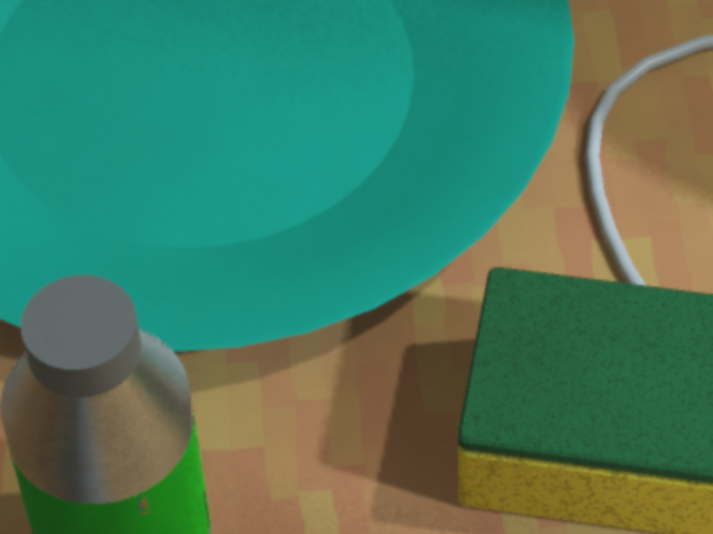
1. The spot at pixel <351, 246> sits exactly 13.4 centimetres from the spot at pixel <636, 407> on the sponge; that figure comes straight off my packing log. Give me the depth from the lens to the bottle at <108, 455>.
75.9 centimetres
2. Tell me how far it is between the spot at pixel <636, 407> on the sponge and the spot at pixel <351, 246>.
13.4 centimetres
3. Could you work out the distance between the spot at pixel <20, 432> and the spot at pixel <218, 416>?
13.1 centimetres
